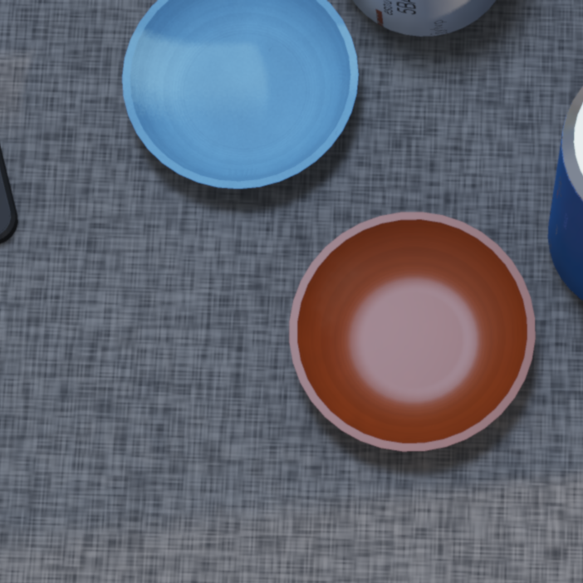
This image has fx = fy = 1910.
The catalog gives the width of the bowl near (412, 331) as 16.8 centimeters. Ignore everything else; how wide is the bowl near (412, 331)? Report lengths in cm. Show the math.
True size ≈ 16.8 cm, as given
So the width is 16.8 cm.
